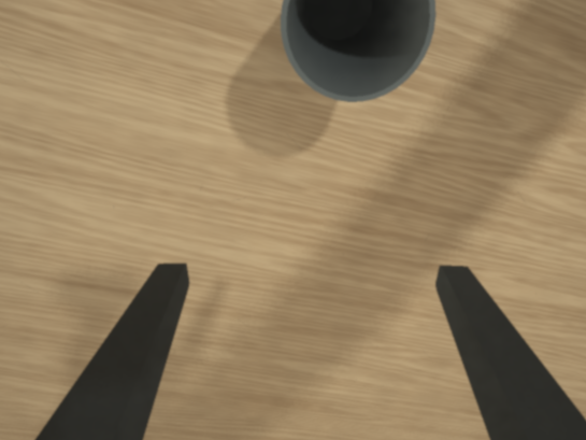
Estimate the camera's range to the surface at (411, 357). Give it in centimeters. 51.5 centimeters.
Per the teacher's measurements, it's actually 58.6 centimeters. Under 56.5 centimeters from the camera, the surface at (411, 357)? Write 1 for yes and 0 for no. 0
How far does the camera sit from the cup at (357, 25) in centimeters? 36.2 centimeters.
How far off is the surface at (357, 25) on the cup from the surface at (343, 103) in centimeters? 6.9 centimeters.
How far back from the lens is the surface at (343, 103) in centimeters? 40.2 centimeters.
